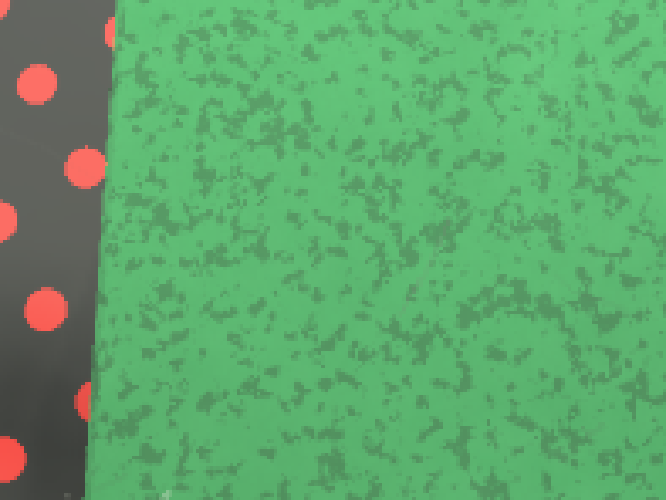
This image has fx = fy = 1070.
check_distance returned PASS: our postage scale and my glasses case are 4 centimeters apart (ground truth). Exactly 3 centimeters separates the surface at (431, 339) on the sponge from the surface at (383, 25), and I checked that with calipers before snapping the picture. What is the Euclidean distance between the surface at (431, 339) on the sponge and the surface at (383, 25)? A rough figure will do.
3 centimeters
